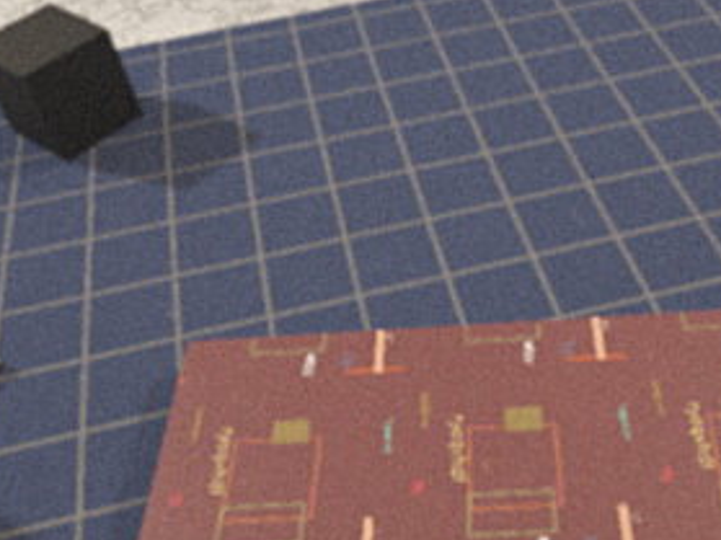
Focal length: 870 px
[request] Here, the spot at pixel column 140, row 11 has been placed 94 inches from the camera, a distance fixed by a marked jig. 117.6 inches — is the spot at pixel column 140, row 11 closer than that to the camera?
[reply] yep
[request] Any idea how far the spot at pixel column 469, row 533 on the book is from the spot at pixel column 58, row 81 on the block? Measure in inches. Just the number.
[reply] 12.7
